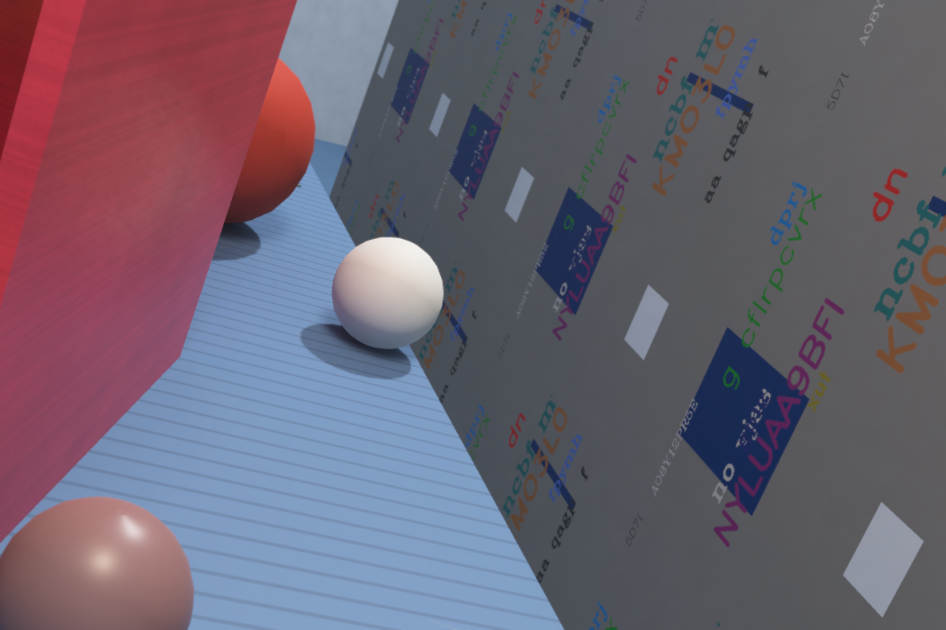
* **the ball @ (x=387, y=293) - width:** 3.9 centimetres
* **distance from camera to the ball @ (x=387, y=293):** 45.2 centimetres
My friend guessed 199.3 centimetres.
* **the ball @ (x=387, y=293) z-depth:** 45.2 centimetres
